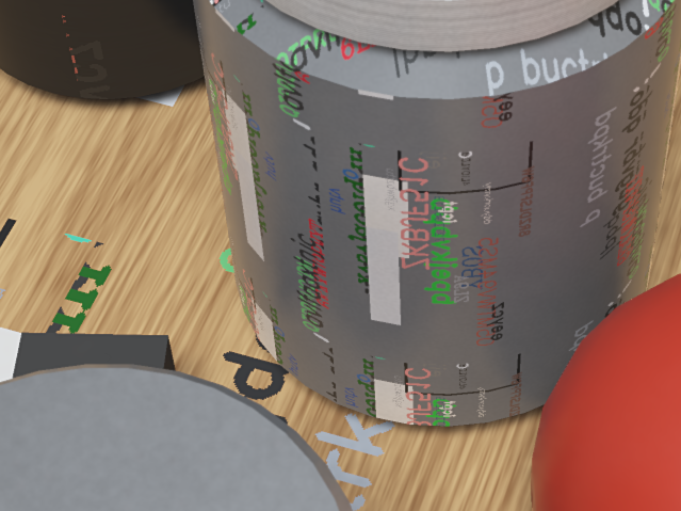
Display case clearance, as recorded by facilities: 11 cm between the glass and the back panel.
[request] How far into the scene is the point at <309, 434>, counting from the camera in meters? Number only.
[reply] 0.366
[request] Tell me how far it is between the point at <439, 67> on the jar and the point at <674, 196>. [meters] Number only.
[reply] 0.131
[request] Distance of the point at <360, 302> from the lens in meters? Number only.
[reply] 0.331
